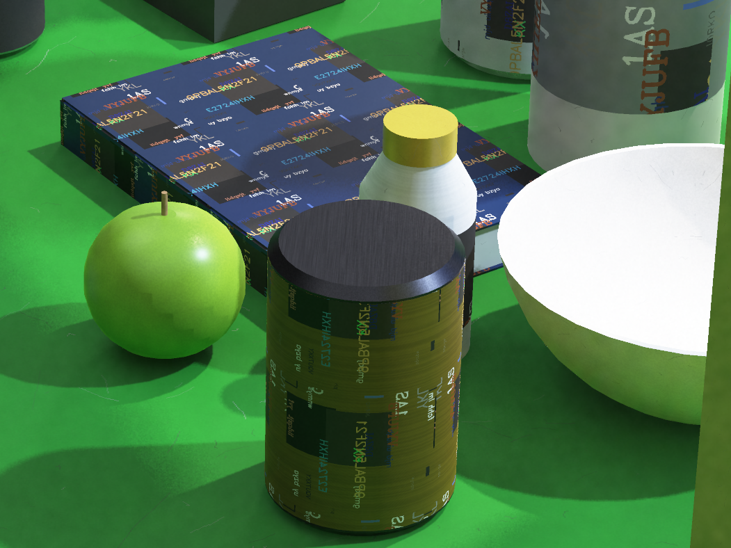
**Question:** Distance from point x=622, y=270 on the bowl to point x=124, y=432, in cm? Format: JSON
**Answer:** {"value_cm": 23.1}

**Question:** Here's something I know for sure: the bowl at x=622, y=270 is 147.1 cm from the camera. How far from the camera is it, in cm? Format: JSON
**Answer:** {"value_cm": 147.1}

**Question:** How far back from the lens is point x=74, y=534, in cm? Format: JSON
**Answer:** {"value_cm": 132.2}

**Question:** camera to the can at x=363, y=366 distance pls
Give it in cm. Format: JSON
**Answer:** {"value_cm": 128.3}

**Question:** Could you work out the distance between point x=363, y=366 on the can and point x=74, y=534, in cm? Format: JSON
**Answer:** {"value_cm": 13.4}

